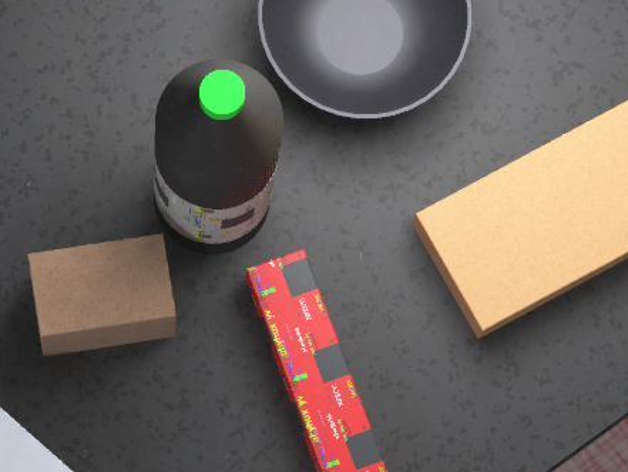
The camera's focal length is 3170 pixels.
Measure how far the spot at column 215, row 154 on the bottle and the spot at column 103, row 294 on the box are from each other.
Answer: 0.2 m.
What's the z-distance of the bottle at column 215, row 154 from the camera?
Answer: 2.13 m.
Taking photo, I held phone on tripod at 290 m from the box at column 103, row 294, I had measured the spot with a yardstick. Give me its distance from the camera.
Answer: About 2.29 m, going by the photo. Is 290 m a typo?
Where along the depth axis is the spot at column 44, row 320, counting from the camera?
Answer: 2.28 m.
